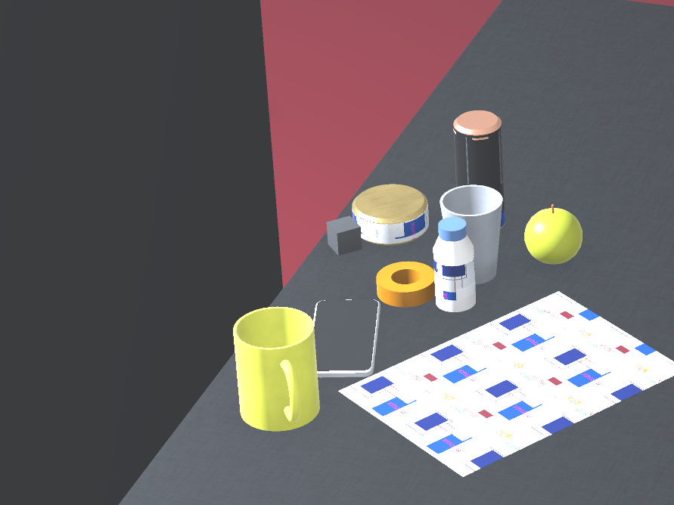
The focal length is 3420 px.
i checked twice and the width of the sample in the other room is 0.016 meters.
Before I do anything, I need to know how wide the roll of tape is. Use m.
0.06
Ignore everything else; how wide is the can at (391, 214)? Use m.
0.08
